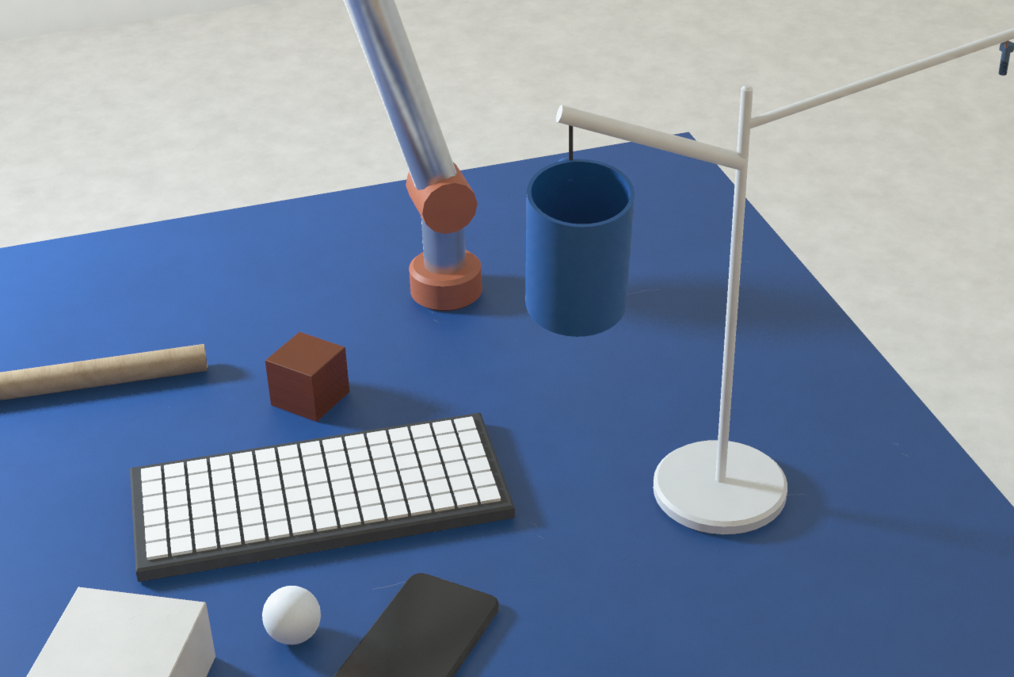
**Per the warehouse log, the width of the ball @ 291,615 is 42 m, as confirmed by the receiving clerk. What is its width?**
Roughly 42 mm. The 42 m figure must have the wrong number or unit.

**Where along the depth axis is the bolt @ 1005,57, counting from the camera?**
1125 mm

